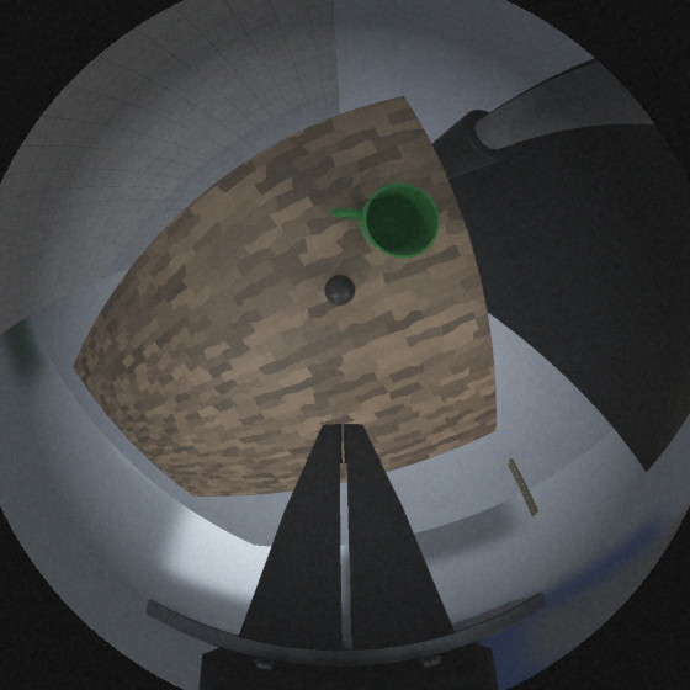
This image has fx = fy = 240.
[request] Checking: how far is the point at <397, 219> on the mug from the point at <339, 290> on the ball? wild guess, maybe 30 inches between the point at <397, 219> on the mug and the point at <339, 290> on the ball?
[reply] about 5.1 inches
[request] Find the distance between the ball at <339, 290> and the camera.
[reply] about 11.8 inches
